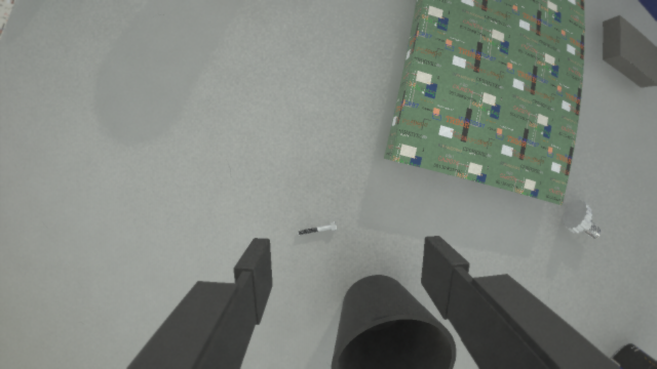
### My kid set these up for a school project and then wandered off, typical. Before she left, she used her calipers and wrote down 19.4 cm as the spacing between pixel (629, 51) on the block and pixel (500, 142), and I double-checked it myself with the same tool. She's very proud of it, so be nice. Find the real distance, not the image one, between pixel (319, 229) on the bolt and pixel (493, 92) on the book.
approx. 15.8 cm

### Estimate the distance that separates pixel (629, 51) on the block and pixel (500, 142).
19.4 cm

